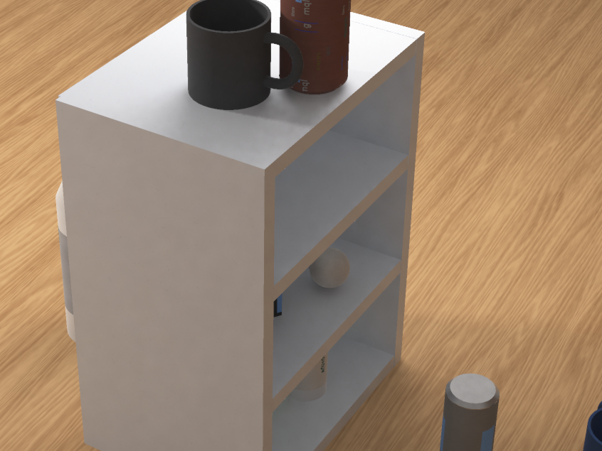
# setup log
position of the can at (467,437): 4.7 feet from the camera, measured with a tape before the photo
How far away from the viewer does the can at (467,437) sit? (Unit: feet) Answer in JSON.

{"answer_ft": 4.7}

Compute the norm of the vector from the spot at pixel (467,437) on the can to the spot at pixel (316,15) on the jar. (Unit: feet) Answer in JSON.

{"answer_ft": 1.5}

